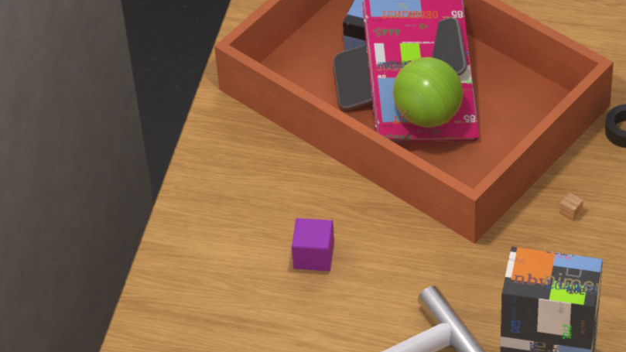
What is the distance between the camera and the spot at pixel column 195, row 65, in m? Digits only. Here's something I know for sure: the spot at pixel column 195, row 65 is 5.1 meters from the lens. 5.1
